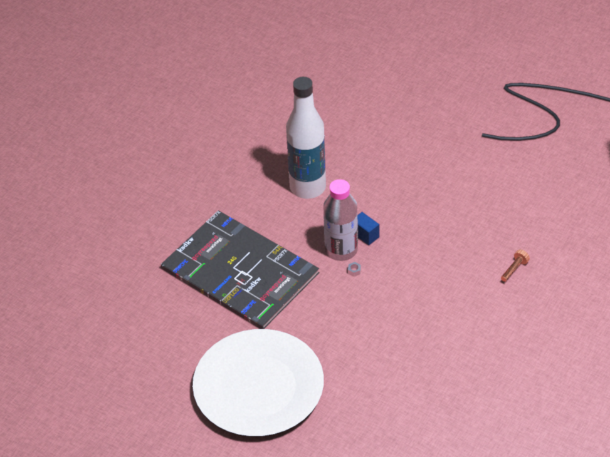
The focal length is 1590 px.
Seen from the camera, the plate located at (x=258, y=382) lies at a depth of 234 cm.
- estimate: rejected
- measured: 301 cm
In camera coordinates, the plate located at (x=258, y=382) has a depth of 301 cm.
